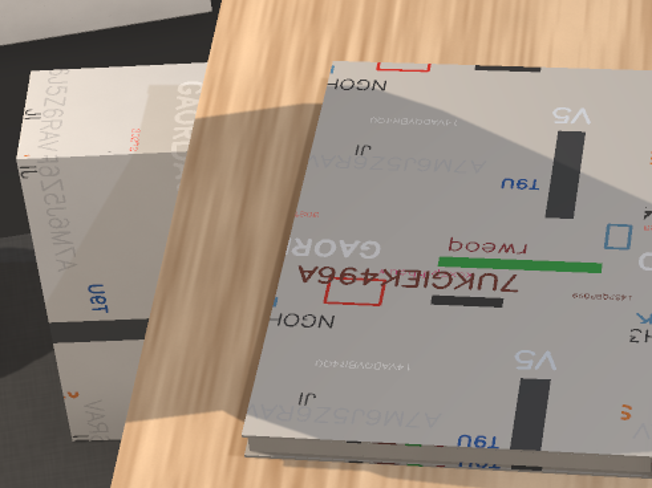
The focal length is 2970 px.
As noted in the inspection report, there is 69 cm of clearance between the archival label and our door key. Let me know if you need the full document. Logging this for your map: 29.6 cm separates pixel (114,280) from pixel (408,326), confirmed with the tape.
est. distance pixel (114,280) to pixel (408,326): 29.6 cm
